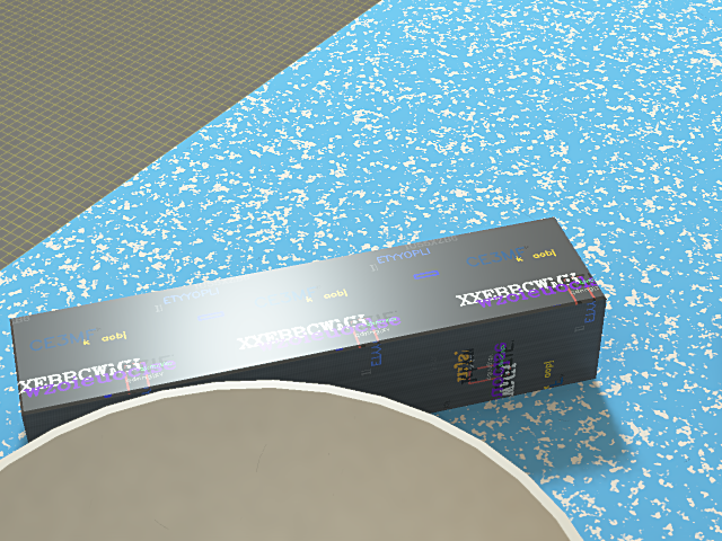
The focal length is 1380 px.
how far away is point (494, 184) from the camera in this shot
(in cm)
about 54.7 centimetres
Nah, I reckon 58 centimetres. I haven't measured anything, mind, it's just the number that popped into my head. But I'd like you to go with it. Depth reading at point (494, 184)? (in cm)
about 54.7 centimetres
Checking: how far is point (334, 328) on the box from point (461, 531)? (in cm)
about 8.3 centimetres
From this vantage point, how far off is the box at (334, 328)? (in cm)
about 42.9 centimetres
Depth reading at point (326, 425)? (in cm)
about 38.9 centimetres
